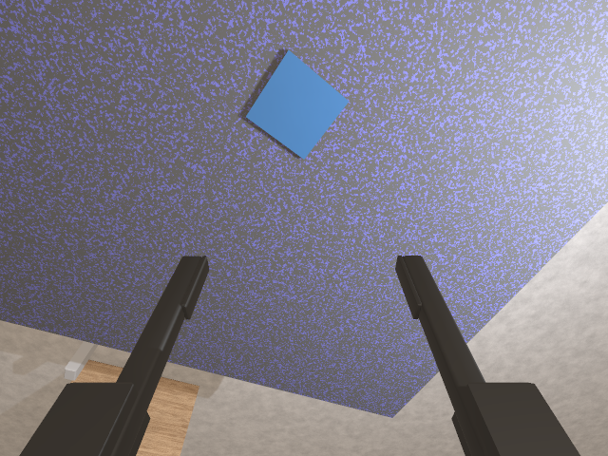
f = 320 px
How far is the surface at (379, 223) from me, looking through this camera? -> The surface at (379, 223) is at a depth of 20 inches.
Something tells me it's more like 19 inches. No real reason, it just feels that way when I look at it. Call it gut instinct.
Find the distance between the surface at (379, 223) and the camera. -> Relative to the camera, the surface at (379, 223) sits at a depth of 20 inches.
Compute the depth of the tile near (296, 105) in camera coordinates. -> The distance from the camera to the tile near (296, 105) is 16 inches.
